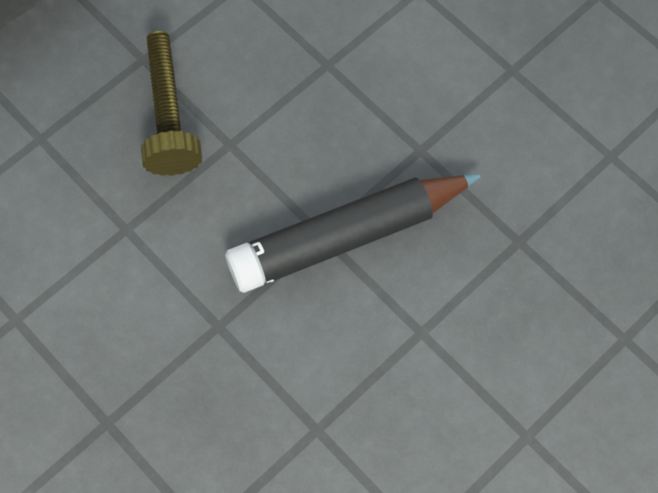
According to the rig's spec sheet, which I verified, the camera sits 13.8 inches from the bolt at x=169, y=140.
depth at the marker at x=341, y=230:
13.6 inches
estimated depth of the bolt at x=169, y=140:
13.8 inches
